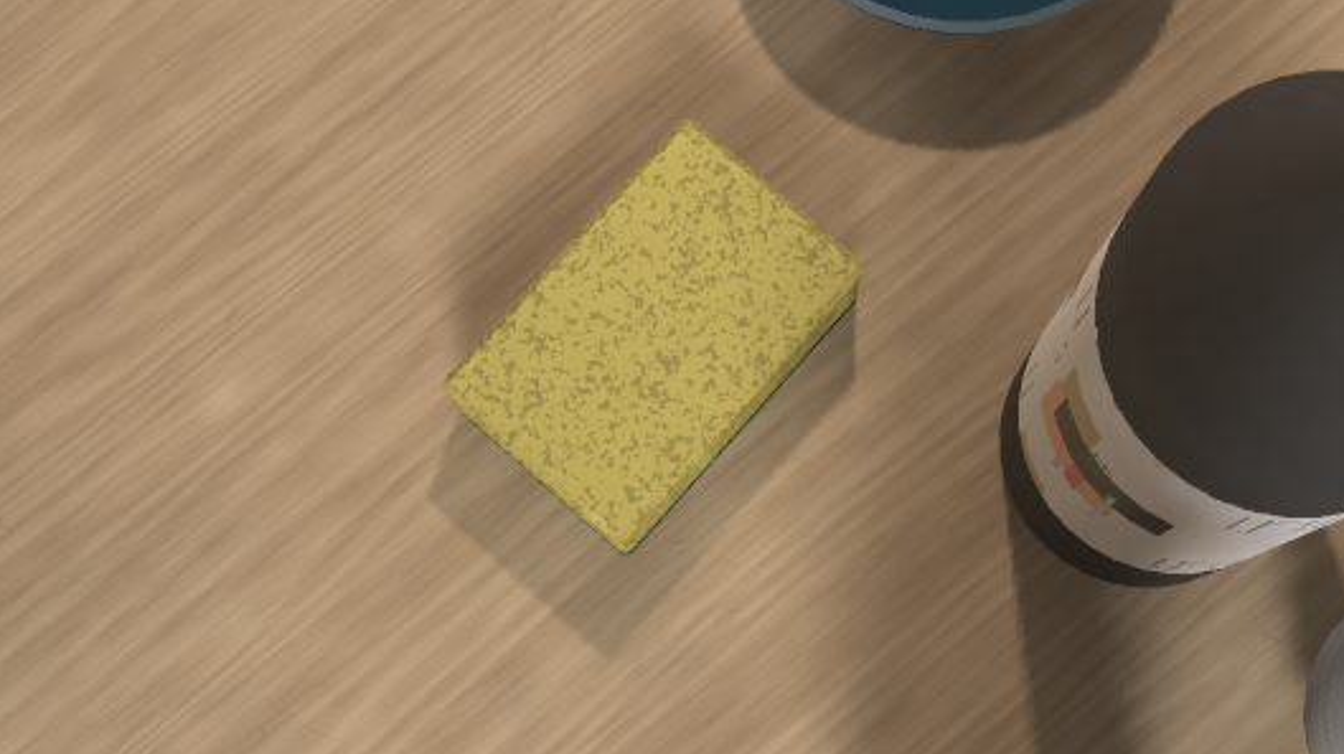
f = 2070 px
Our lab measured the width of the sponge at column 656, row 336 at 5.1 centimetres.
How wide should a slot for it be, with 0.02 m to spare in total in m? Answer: That comes to 0.071 m.
